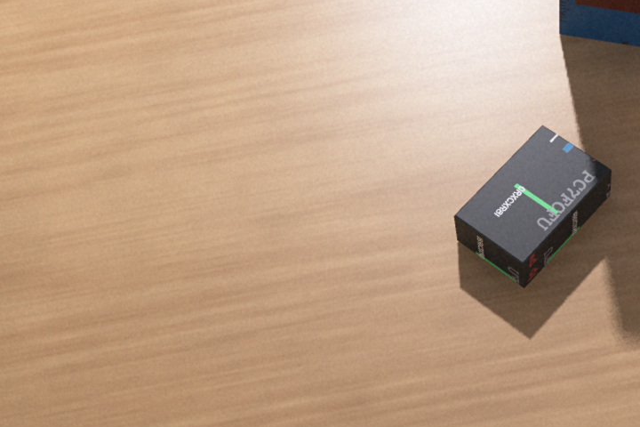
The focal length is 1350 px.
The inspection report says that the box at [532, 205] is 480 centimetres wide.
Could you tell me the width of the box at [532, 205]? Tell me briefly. I think there's been a mix-up: it looks like 5.1 centimetres, not 480 centimetres.
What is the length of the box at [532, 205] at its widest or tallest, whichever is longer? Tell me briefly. Somewhere around 7.6 centimetres.
